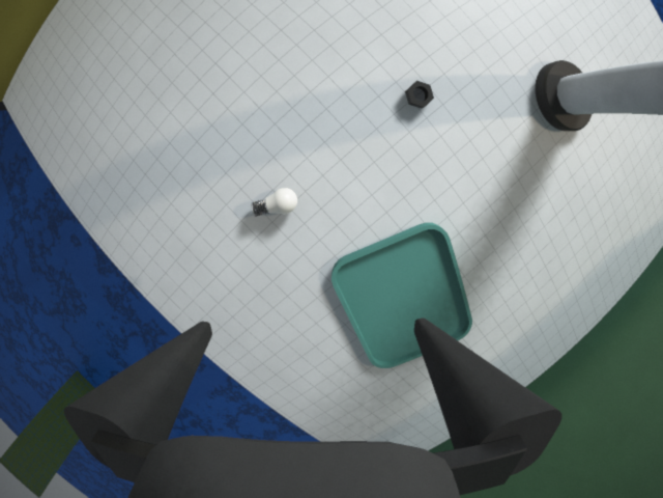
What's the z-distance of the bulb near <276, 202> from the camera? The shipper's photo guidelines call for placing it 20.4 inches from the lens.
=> 12.4 inches.
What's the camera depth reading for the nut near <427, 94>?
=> 11.6 inches.
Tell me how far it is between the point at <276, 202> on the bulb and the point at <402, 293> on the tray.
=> 7.1 inches.
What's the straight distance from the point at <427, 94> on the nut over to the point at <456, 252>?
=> 7.2 inches.
